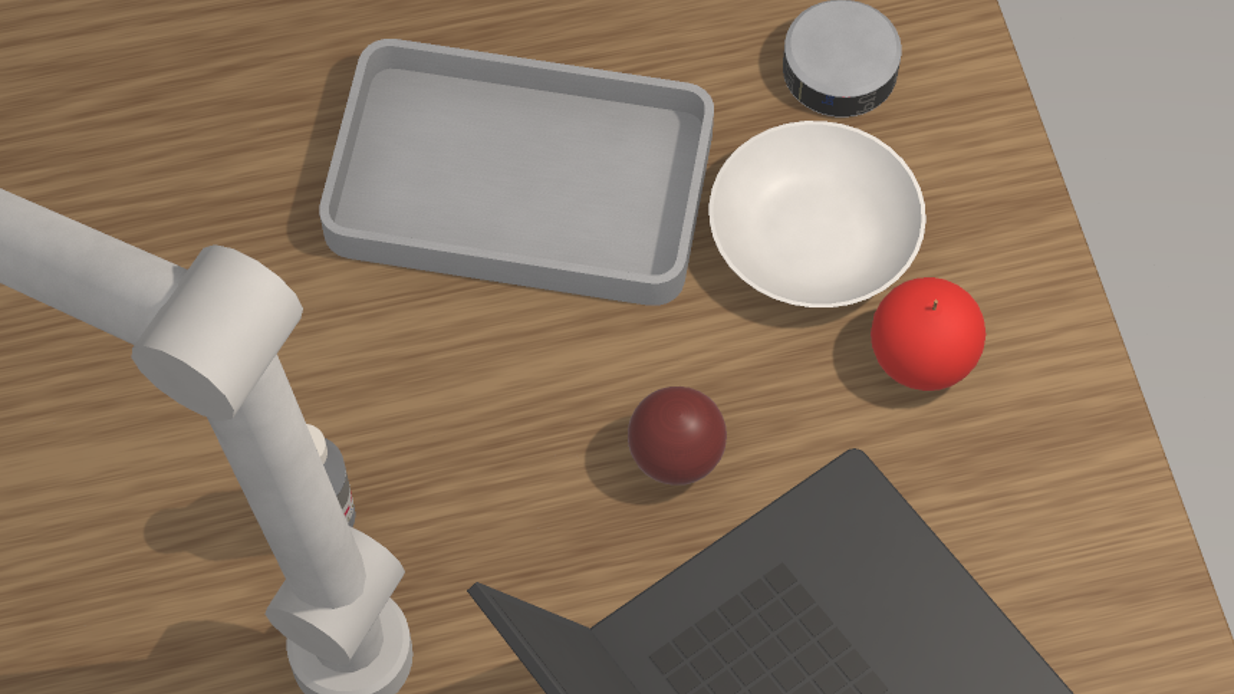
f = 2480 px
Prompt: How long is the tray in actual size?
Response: around 0.27 m

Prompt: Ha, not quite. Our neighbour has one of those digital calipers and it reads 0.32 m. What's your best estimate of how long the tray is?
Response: 0.32 m

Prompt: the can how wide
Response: around 0.1 m

